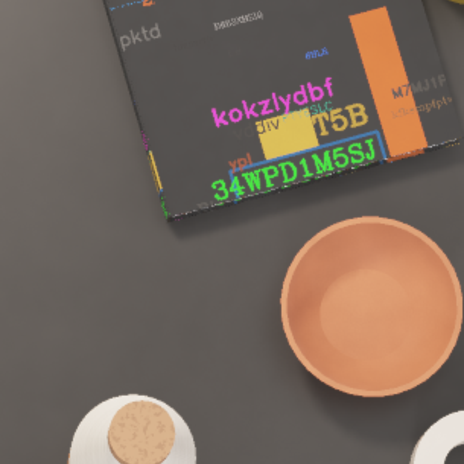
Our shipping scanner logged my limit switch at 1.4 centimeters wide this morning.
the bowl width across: 9 centimeters
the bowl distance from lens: 178 centimeters
